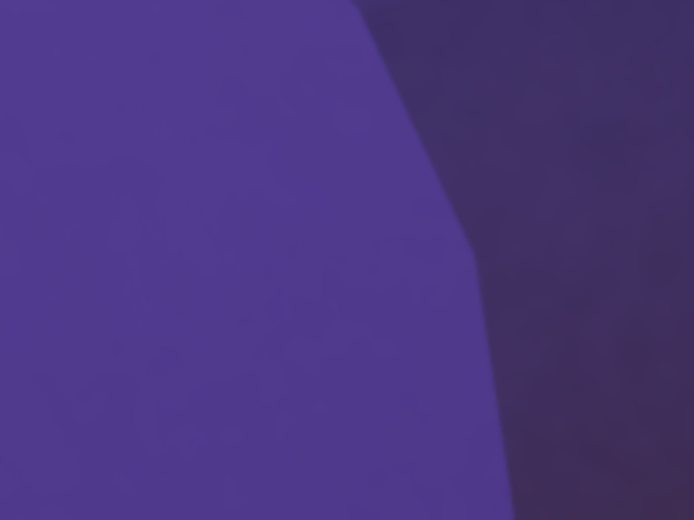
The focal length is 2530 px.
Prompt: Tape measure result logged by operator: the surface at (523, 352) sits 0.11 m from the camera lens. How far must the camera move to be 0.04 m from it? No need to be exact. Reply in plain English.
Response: Going by the figure you gave, it's 0.07 m.

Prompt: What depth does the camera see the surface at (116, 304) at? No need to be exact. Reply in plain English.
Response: The depth is 0.13 m.

